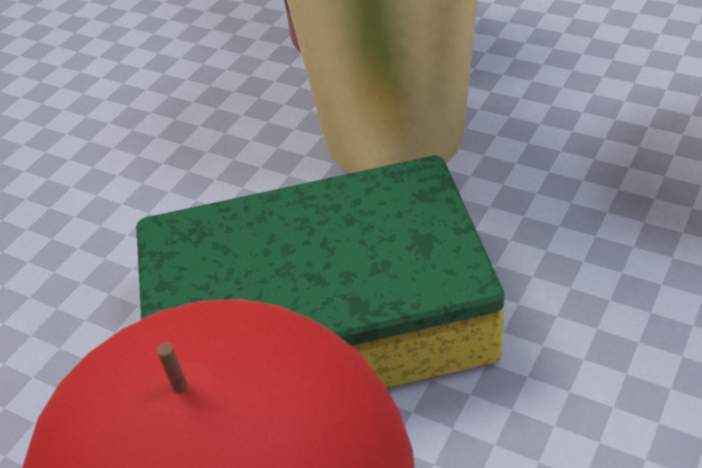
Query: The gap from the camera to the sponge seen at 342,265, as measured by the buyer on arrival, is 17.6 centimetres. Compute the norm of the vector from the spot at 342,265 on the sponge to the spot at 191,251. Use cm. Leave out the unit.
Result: 3.3
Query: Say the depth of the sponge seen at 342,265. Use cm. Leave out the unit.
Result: 17.6
